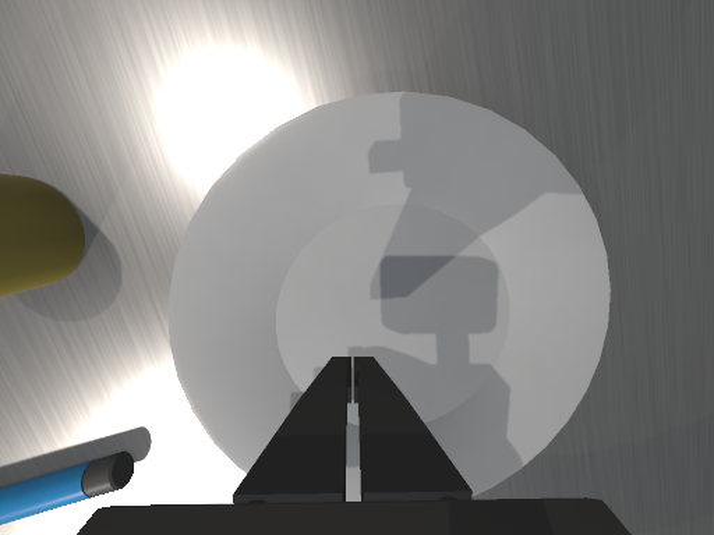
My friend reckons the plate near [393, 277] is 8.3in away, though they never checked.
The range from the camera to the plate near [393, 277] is 6in.
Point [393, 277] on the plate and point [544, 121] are 4.1in apart.
